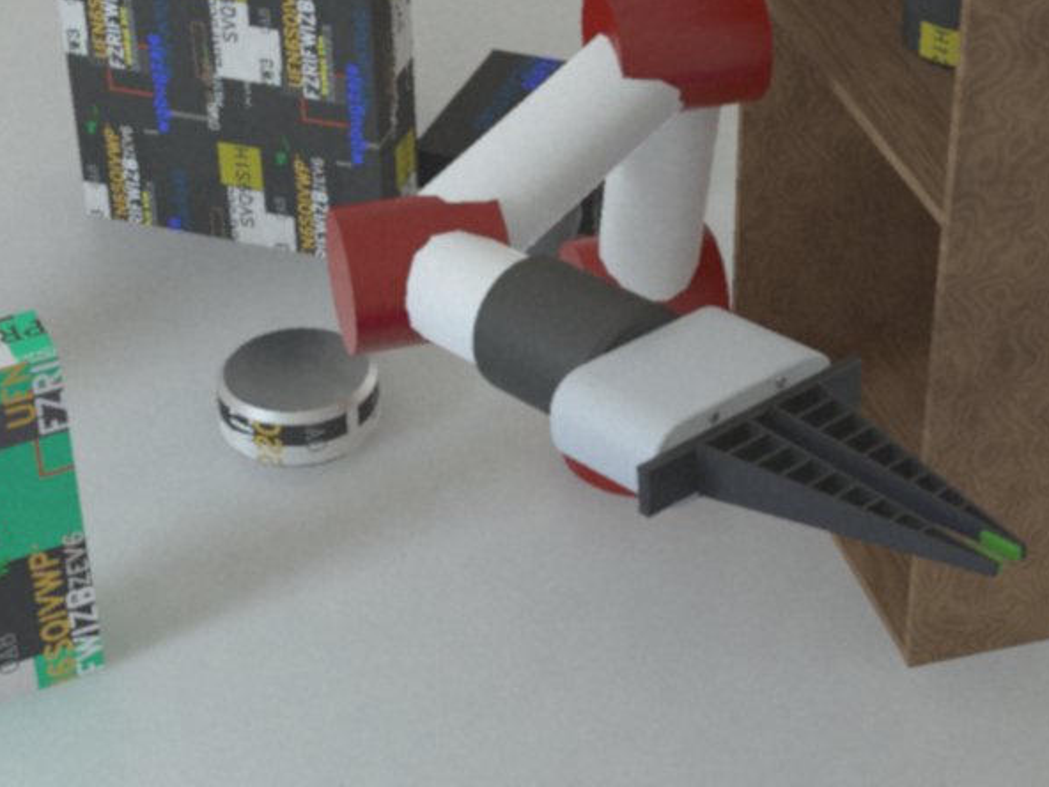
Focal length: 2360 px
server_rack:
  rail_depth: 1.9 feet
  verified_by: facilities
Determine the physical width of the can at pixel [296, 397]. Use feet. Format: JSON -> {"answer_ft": 0.3}
